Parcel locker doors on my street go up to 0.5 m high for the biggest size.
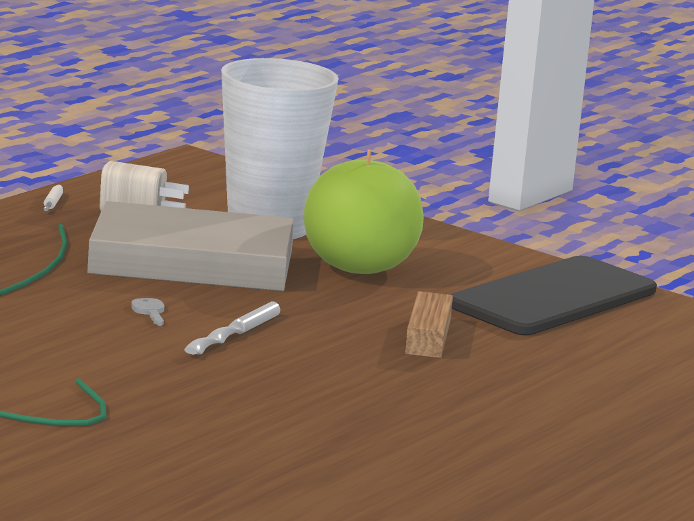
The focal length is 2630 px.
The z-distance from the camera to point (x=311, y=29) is 5.7 m.
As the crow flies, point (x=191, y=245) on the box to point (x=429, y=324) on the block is 0.2 m.
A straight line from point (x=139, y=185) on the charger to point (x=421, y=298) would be 0.3 m long.
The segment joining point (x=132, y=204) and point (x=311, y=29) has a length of 3.9 m.
